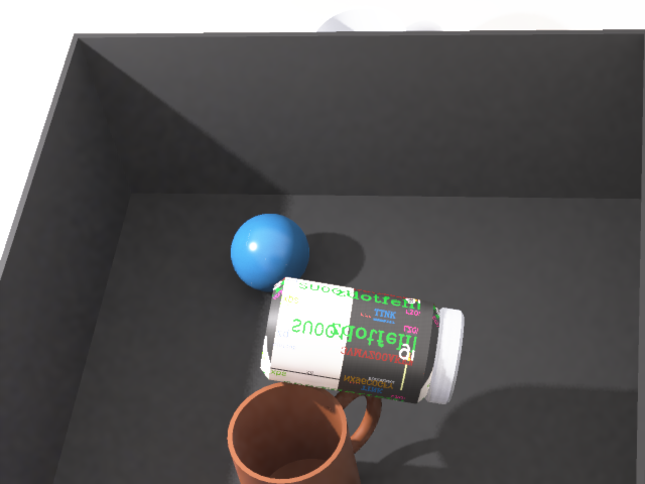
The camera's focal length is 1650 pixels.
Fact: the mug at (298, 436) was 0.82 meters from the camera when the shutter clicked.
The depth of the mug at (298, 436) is 0.82 meters.
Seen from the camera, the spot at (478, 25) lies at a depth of 1.03 meters.
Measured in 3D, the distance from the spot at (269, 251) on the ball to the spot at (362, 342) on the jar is 0.14 meters.
